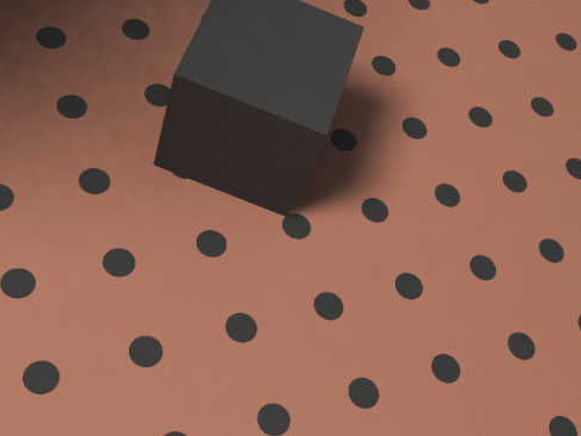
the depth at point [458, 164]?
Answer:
0.358 m
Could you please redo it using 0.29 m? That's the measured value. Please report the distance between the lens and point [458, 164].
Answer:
0.29 m
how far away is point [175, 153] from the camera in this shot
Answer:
0.254 m
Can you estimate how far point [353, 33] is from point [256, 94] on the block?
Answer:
0.037 m
